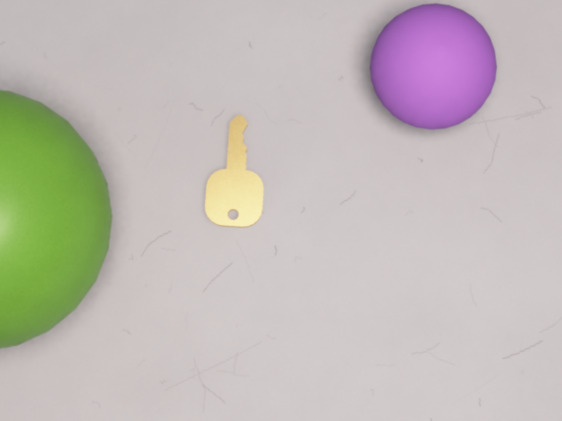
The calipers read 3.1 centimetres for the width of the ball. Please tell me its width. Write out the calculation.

Actual span ≈ 3.1 cm (as stated)
There's nothing to calculate: the width is 3.1 cm.
